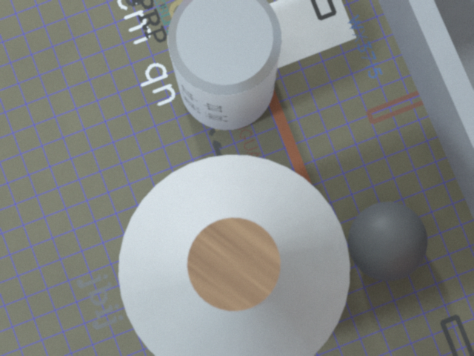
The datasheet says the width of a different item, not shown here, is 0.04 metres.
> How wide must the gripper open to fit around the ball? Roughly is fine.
approximately 0.04 metres
